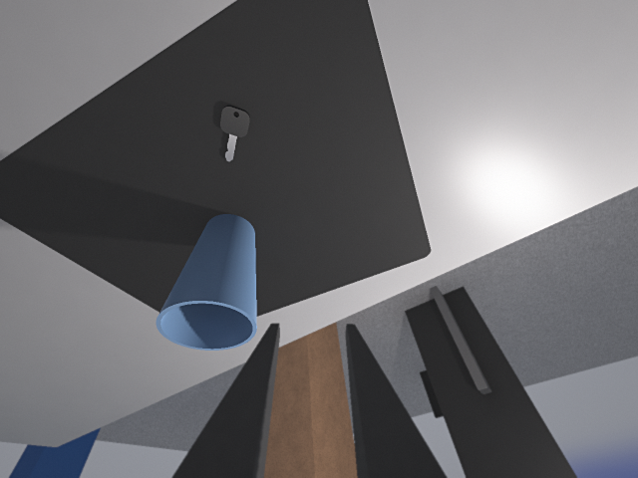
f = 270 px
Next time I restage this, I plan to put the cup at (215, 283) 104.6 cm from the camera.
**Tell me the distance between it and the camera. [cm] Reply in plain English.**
Relative to the camera, the cup at (215, 283) sits at a depth of 19 cm.

